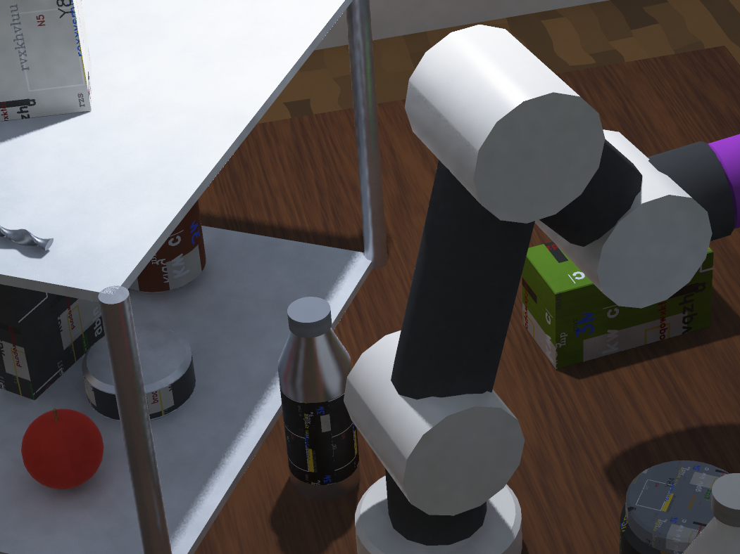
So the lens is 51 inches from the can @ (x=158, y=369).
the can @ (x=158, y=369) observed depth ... 51 inches.
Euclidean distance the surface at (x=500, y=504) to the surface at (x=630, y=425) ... 5 inches.
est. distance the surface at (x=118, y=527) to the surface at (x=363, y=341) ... 9 inches.
